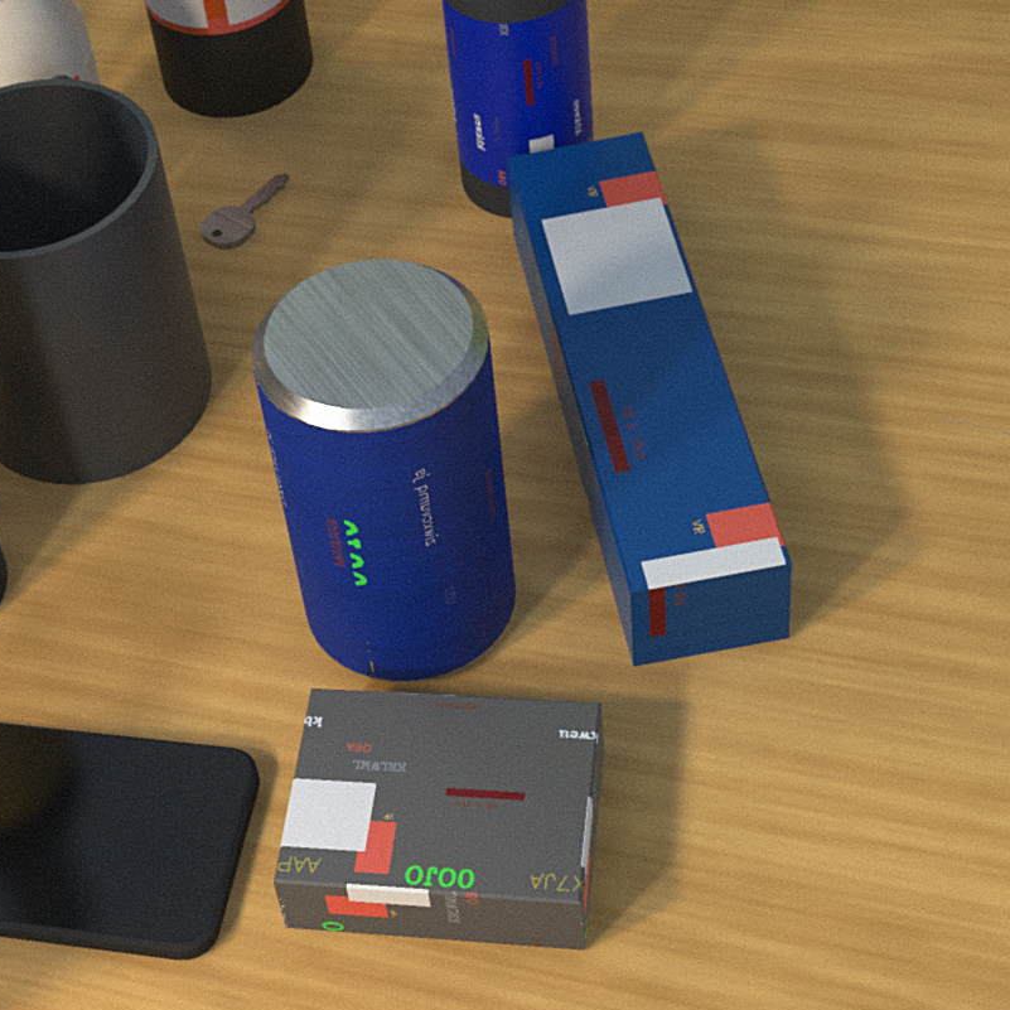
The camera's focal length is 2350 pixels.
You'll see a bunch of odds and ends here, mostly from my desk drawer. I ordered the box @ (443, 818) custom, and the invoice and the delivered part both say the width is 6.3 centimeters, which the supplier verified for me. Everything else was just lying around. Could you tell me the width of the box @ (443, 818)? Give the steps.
True size = 6.3 cm, as given
Answer: 6.3 cm
